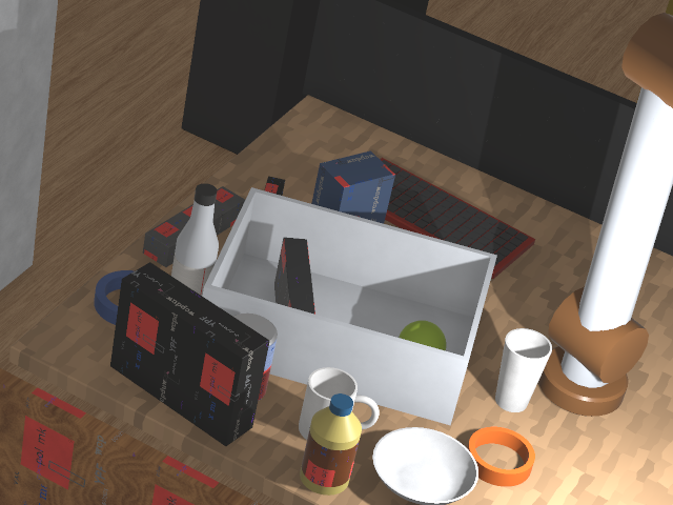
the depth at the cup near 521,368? 2.65 metres
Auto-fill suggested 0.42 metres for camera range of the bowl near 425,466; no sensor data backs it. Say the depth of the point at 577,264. 3.03 metres
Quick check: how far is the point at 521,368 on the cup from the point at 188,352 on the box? 0.48 metres
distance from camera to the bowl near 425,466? 2.58 metres
